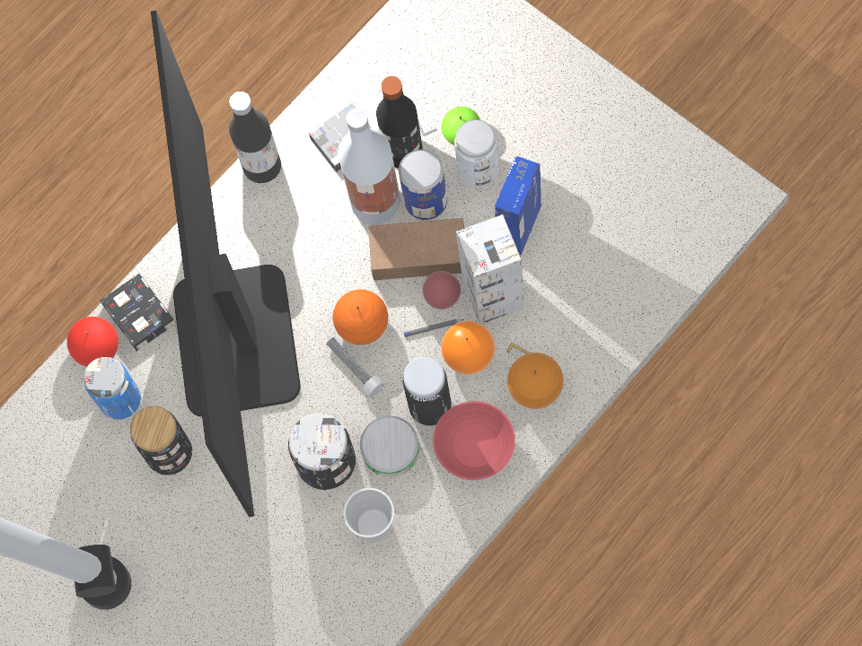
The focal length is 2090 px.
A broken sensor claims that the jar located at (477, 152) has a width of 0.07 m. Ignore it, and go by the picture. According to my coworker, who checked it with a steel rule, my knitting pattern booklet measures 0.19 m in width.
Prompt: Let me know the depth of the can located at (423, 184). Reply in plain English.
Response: The distance between the lens and the can located at (423, 184) is 3.05 m.

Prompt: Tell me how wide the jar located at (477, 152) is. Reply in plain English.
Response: The jar located at (477, 152) has a width of 0.06 m.

